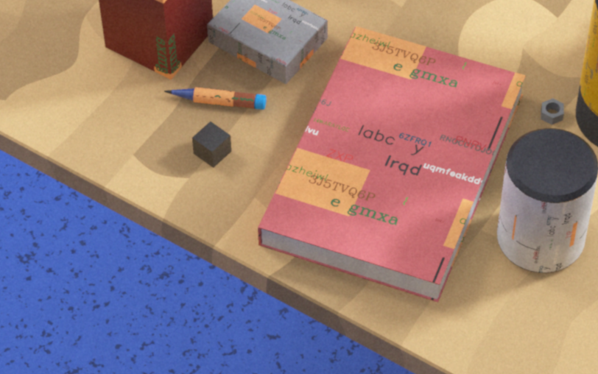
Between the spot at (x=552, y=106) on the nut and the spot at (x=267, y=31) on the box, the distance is 0.26 m.
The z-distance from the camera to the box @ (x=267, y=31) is 1.75 m.
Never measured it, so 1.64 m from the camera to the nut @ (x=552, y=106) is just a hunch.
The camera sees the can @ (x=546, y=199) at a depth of 1.54 m.
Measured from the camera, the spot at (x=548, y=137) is 1.58 m away.
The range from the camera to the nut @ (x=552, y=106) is 1.73 m.
